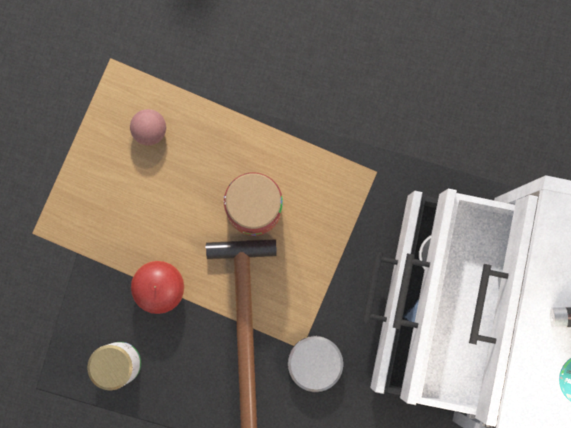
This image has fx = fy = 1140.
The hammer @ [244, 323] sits 5.8 ft from the camera.
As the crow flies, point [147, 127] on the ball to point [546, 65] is 3.7 ft.
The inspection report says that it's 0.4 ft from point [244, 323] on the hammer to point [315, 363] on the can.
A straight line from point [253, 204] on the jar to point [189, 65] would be 3 ft long.
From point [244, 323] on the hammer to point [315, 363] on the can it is 0.4 ft.
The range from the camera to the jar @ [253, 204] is 5.3 ft.
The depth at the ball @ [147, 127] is 5.6 ft.
